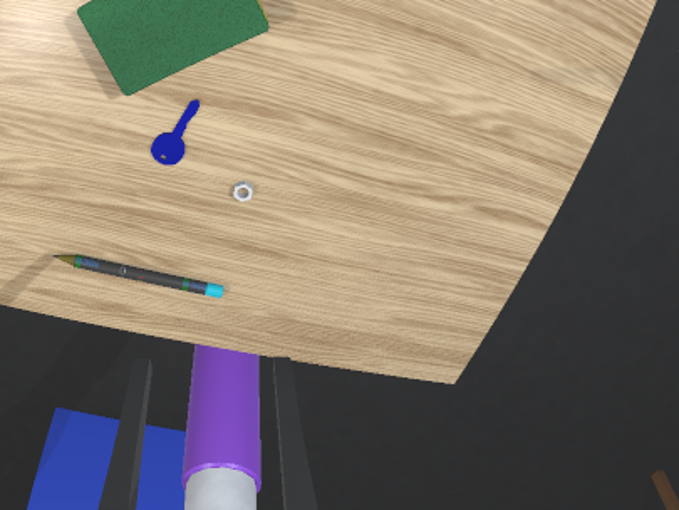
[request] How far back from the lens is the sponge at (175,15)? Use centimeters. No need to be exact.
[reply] ~30 centimetres
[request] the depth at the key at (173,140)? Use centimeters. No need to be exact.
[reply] ~37 centimetres
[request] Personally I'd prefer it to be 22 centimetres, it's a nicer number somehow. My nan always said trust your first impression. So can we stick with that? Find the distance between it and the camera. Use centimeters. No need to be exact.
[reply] ~37 centimetres
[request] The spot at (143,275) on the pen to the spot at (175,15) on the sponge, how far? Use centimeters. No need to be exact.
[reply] ~21 centimetres
